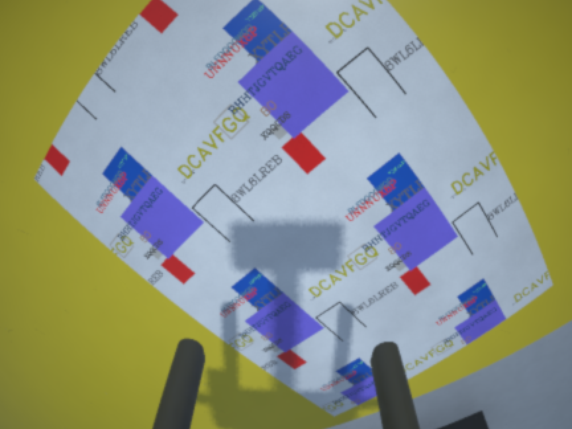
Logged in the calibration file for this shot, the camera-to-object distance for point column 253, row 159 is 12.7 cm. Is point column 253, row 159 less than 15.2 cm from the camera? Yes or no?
yes
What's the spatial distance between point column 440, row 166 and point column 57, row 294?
19.8 cm
